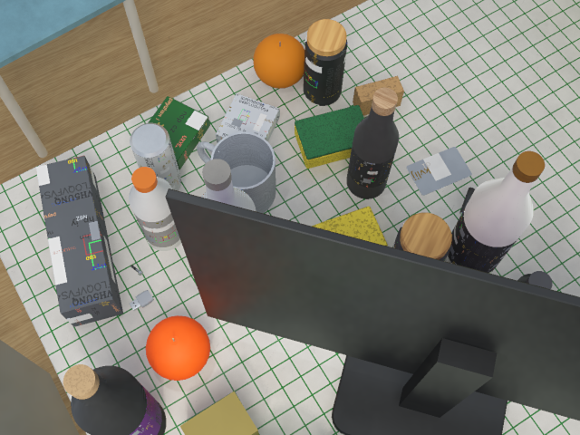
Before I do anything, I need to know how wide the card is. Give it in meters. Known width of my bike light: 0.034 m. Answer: Something like 0.053 m.
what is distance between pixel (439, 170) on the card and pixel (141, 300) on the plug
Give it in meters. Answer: Close to 0.478 m.
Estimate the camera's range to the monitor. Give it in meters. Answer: 0.745 m, roughly.
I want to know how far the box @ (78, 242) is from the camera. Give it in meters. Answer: I'd estimate 1.001 m.
